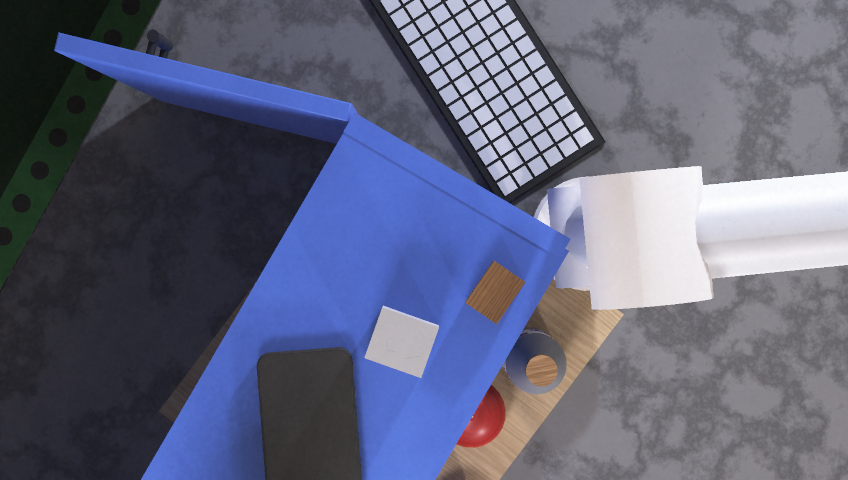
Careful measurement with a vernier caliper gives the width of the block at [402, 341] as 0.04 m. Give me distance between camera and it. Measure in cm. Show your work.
Actual size = 4.0 cm (from the question)
Opposite edges: (374, 332), (430, 351)
Apparent size = √((430 - 374)² + (351 - 332)²) = 59 px
Focal length ≈ 2060 px
Depth = focal length × actual size / apparent size = 2060 × 4.0 / 59 = 139.7 cm
